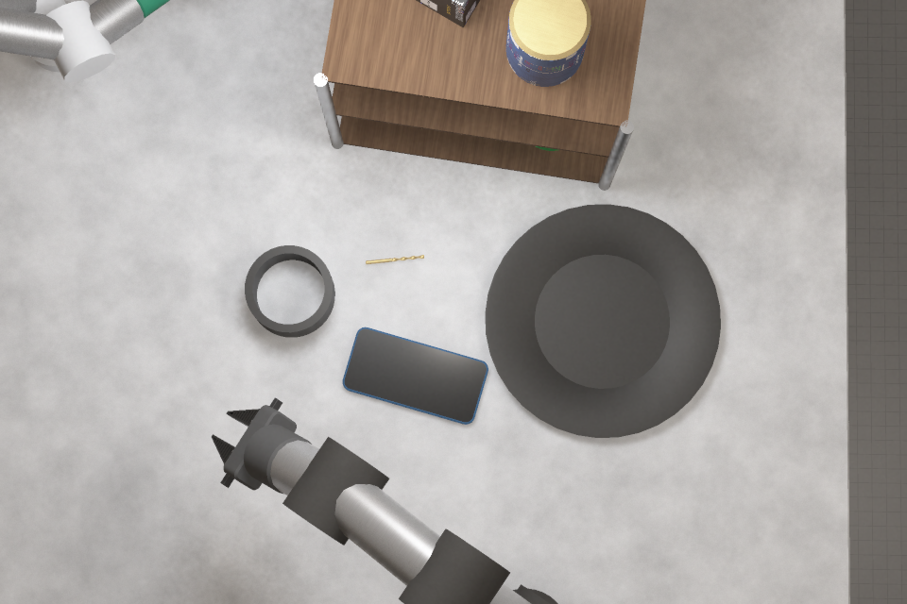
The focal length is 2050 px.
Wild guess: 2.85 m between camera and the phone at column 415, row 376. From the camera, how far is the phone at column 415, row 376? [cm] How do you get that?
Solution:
Actual span ≈ 7.0 cm
Opposite edges: (406, 406), (424, 344)
Apparent span = sqrt((424 - 406)^2 + (406 - 344)^2) = 65 px
Distance from the camera = focal length * actual span / apparent span = 2050 * 7.0 / 65 = 220.8 cm
